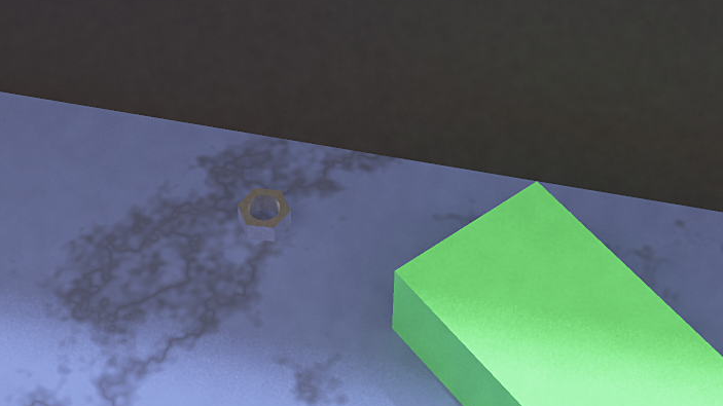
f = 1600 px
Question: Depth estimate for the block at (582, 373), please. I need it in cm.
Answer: 28.6 cm

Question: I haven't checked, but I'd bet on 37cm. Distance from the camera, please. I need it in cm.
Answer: 28.6 cm

